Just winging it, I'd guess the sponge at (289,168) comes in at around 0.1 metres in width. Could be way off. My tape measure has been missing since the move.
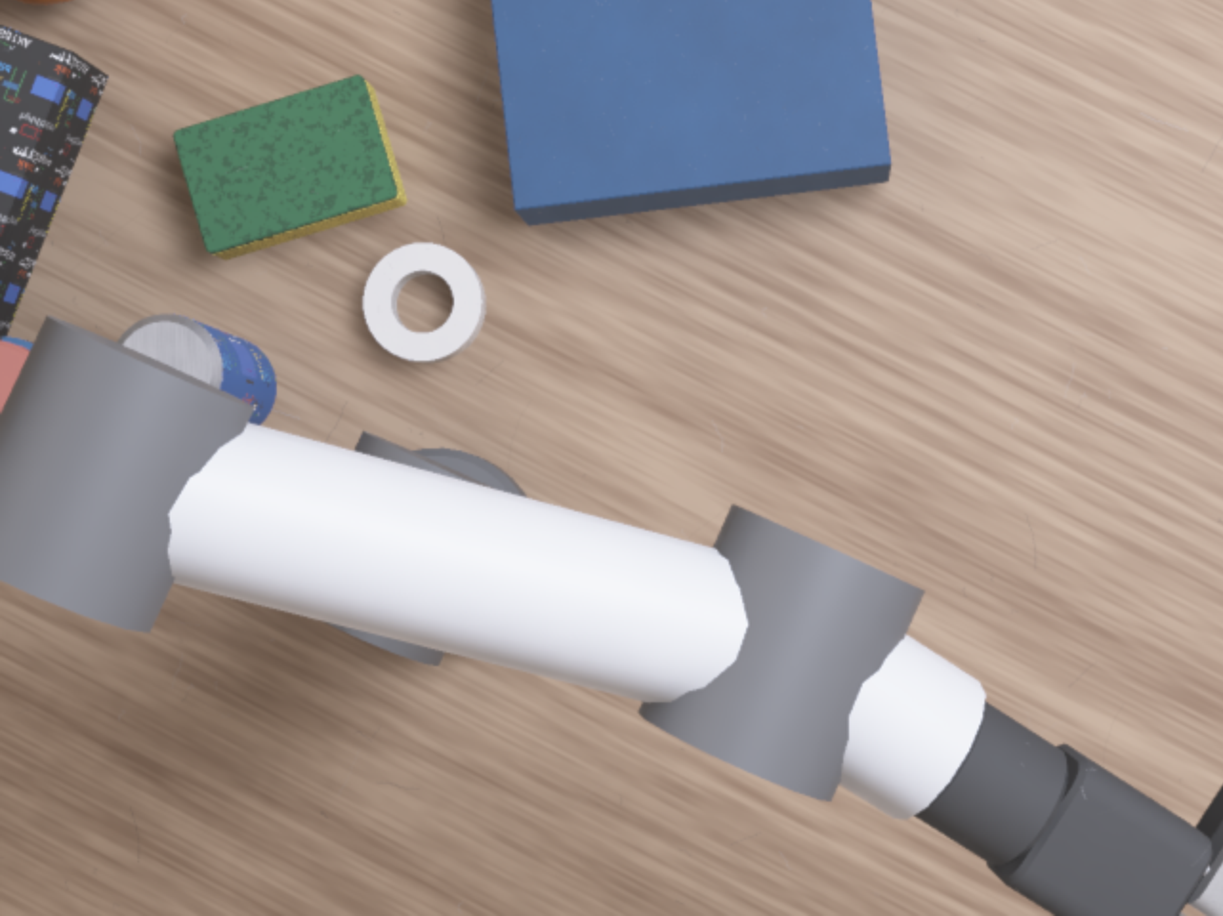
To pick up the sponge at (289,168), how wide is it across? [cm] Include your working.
Distance from the camera ≈ 136.6 cm
Edge pixels: (269, 101), (310, 234)
Size in the image = √((310 - 269)² + (234 - 101)²) = 139 px
Focal length ≈ 2730 px
True size = distance from the camera · size in the image / focal length = 136.6 · 139 / 2730 = 7.0 cm
